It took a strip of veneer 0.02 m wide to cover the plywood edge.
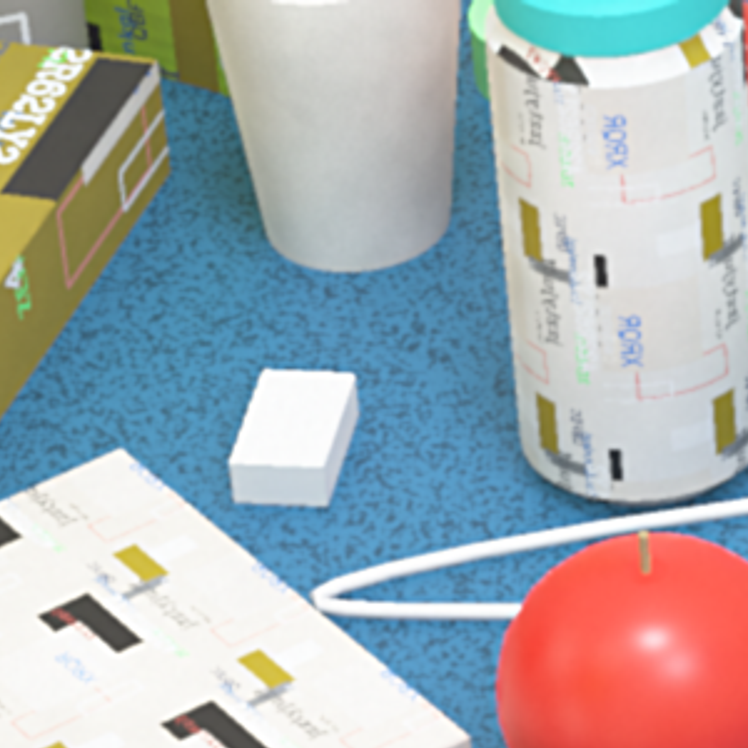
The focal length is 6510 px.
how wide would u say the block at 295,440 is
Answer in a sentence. The true width of the block at 295,440 is 0.03 m.
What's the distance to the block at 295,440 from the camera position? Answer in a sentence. In camera coordinates, the block at 295,440 has a depth of 1.61 m.
